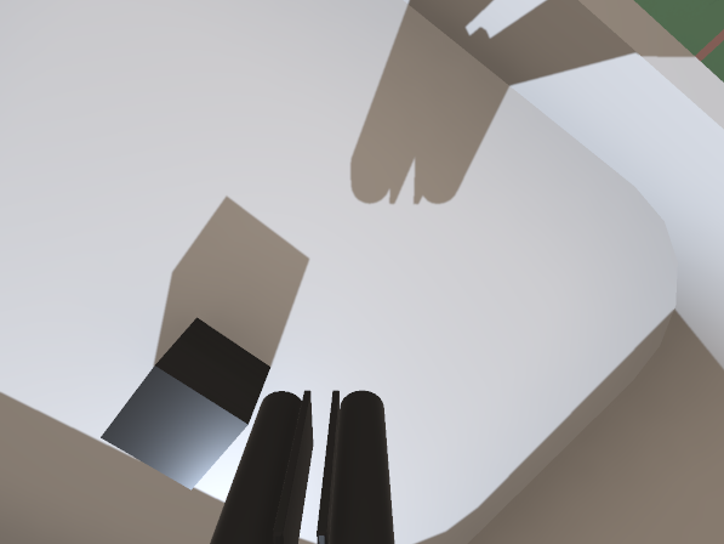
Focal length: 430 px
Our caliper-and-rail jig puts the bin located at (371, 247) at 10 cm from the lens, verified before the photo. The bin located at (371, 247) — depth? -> 10 cm
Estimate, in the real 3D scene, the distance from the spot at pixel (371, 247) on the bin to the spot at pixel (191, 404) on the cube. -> 5.1 cm
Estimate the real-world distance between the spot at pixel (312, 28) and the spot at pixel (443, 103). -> 3.1 cm
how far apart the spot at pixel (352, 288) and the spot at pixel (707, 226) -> 7.4 cm
